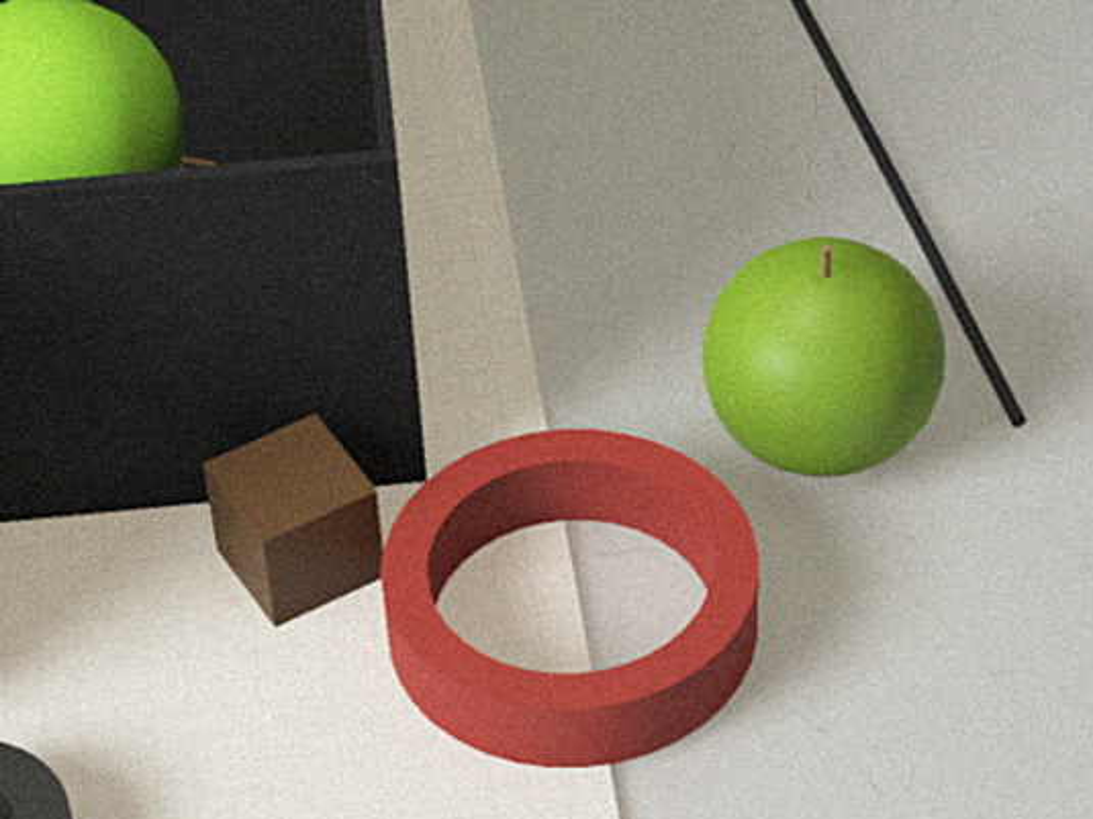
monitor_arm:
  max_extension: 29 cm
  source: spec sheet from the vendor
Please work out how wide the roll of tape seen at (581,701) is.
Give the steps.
Depth ≈ 94.3 cm
Edge pixels: (383, 598), (756, 598)
Span in pixels = 756 − 383 = 373 px
Focal length ≈ 3590 px
Physical span = depth × span in pixels ÷ focal length = 94.3 × 373 ÷ 3590 = 9.8 cm
